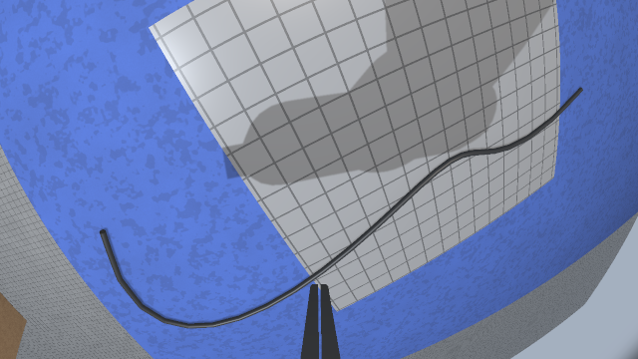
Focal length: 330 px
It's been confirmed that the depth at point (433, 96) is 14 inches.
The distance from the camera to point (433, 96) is 14 inches.
